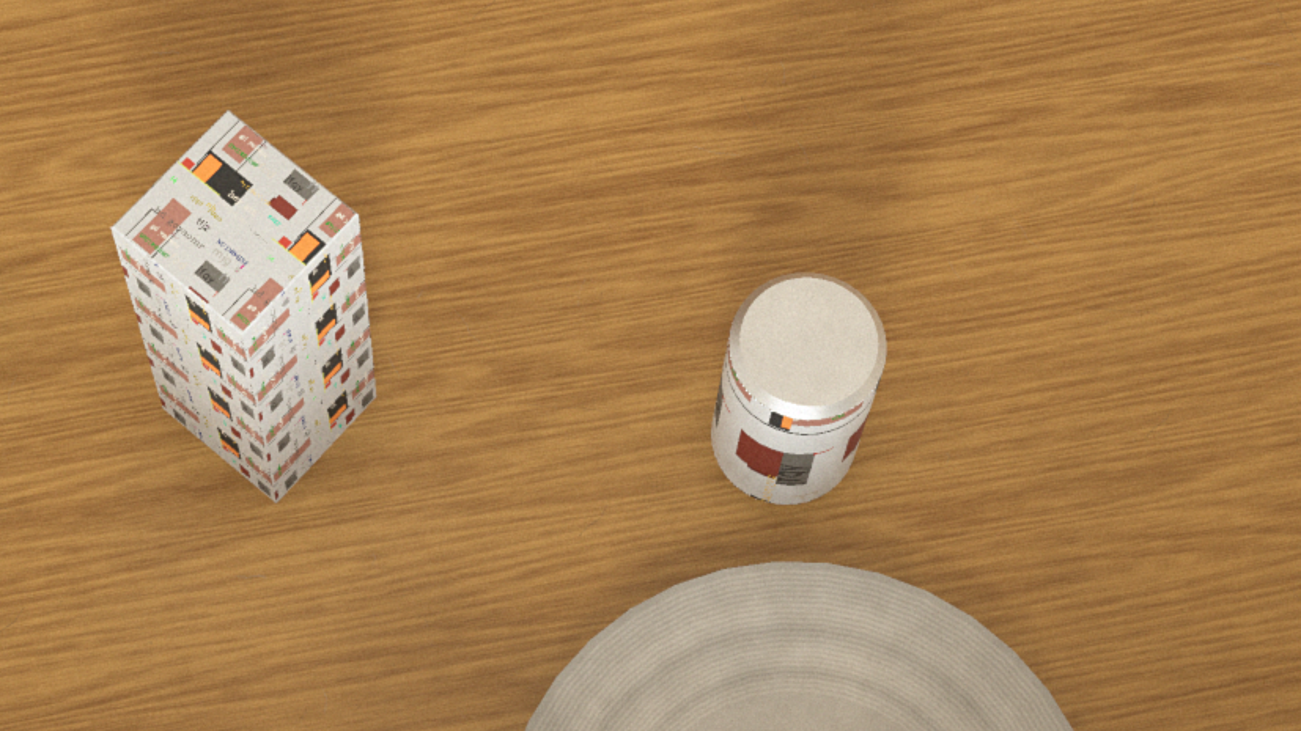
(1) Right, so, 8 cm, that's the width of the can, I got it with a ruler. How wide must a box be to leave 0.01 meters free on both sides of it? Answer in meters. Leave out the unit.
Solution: 0.1
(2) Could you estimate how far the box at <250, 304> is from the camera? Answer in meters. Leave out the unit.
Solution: 1.53
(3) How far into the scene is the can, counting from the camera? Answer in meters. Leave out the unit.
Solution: 1.63
